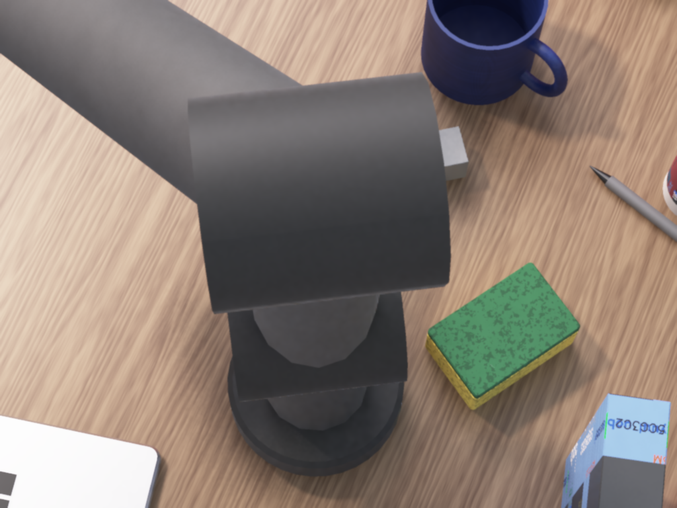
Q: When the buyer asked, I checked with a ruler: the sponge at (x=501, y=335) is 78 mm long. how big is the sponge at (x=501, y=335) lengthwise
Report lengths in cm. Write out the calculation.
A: True size = 7.8 cm (from the question)
No estimate is needed, so the answer is 7.8 cm.
